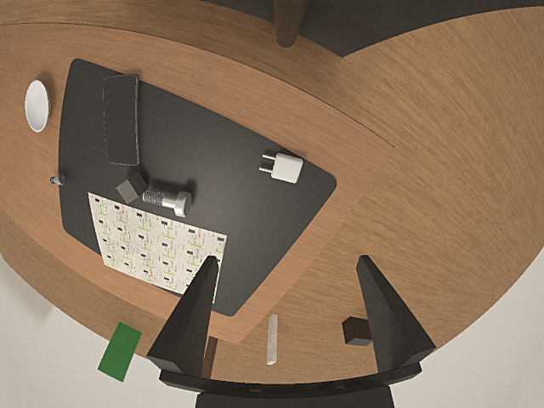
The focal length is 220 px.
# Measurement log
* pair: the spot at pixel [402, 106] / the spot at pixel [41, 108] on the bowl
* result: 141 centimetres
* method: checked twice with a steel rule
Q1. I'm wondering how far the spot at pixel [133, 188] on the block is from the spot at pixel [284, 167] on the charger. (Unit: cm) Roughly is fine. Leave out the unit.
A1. 23

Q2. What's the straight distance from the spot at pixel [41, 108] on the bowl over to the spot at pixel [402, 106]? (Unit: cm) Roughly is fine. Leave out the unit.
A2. 141

